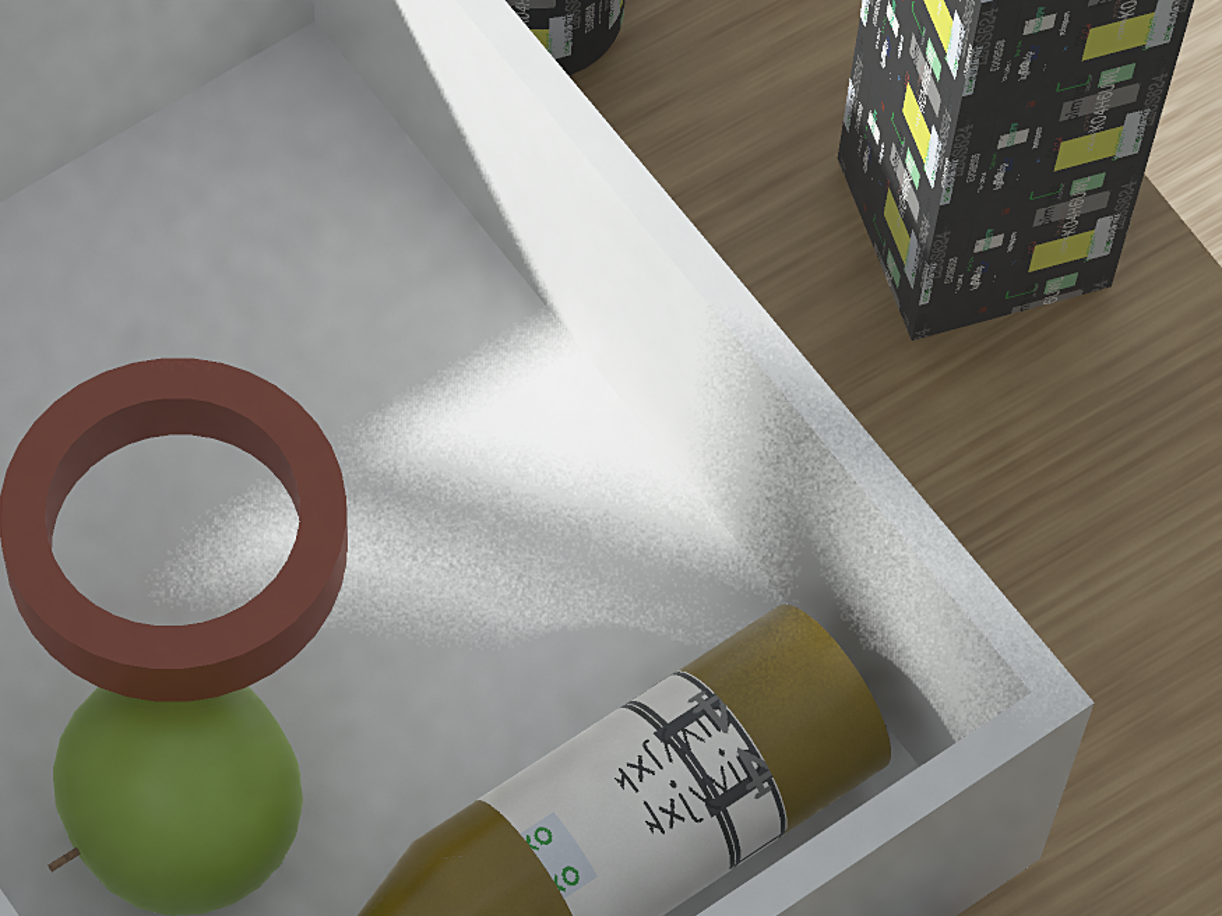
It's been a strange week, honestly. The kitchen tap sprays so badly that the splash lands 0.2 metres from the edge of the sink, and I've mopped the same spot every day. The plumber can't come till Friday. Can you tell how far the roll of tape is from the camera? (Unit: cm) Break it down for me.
True span ≈ 10.3 cm
Edges: (0, 529), (347, 529)
Span in the image = 347 - 0 = 347 px
Focal length ≈ 4040 px
Distance from the camera = focal length * true span / span in the image = 4040 * 10.3 / 347 = 119.9 cm
